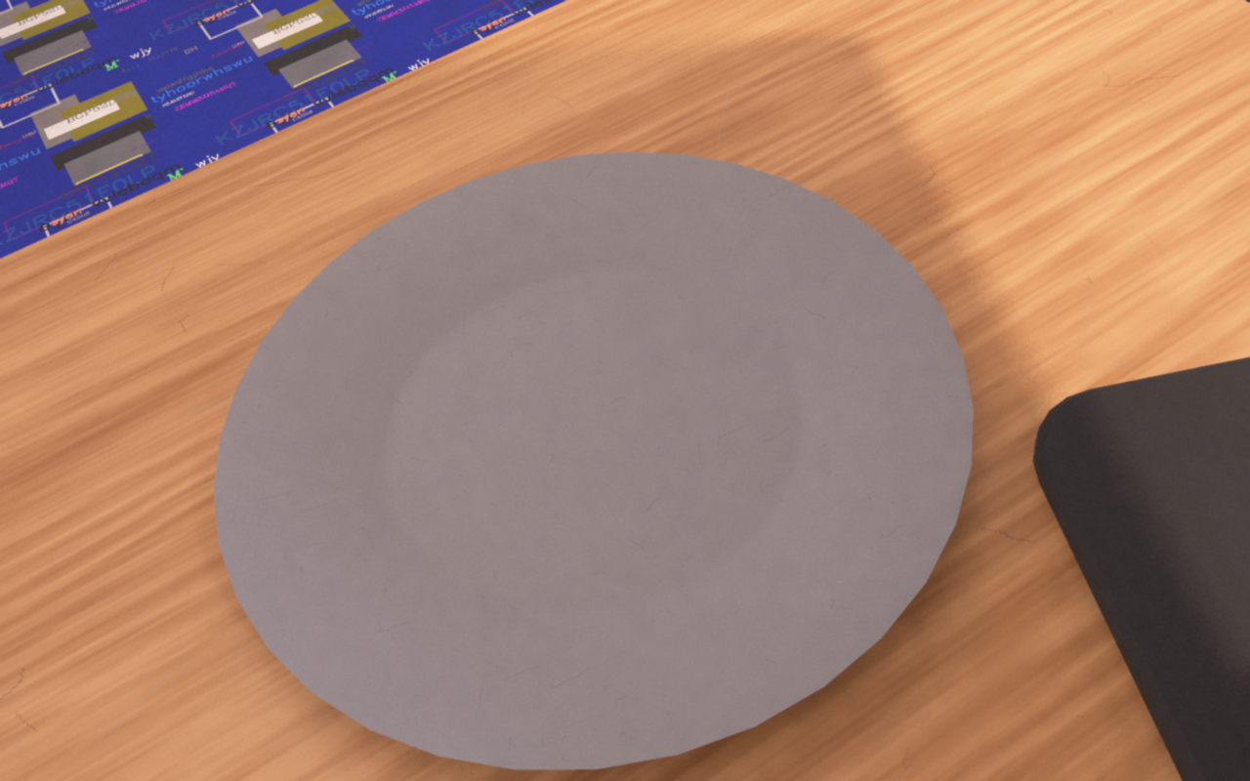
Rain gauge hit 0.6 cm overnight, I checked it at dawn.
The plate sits 35.9 cm from the camera.
